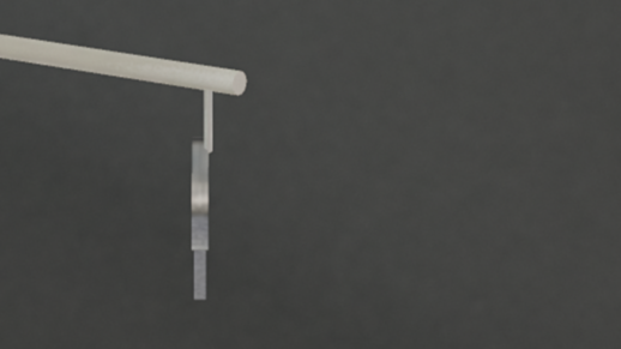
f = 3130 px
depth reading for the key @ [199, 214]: 72.5 cm
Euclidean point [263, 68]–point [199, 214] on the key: 40.1 cm
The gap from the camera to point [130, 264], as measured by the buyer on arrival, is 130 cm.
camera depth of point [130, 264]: 130 cm
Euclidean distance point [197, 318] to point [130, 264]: 3.6 cm
